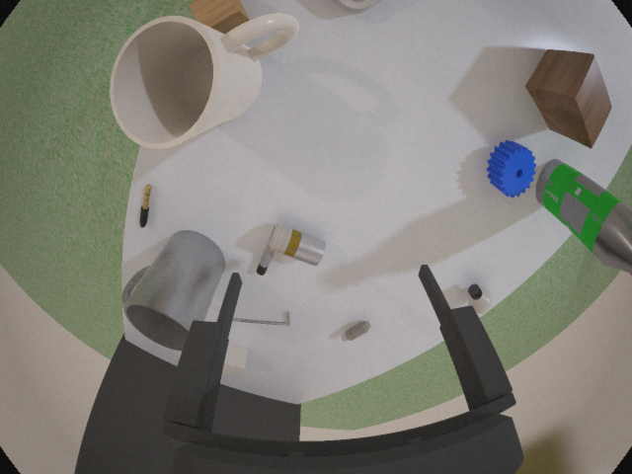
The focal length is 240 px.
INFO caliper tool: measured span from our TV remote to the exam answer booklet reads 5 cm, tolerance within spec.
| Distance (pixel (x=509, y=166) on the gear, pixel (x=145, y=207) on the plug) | 36 cm |
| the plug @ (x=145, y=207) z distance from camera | 20 cm |
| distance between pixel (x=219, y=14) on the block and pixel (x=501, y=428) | 24 cm |
